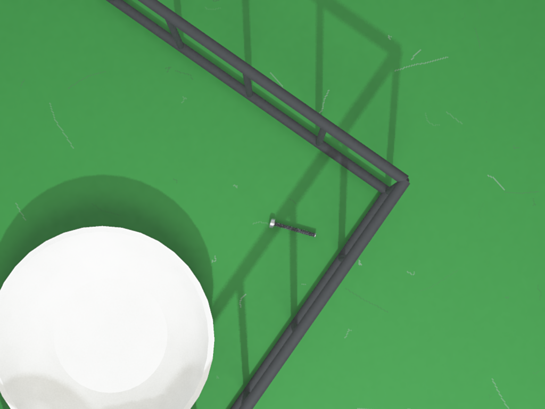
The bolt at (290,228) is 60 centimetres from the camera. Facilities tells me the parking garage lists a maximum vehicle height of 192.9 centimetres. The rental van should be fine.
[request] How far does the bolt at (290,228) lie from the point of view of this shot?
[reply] Based on your figure, 60 centimetres.
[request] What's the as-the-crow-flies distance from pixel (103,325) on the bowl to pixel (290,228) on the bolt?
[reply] Straight line: 12 centimetres.
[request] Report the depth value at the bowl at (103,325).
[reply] The depth is 59.7 centimetres.
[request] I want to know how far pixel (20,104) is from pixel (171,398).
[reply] I get 19.1 centimetres.
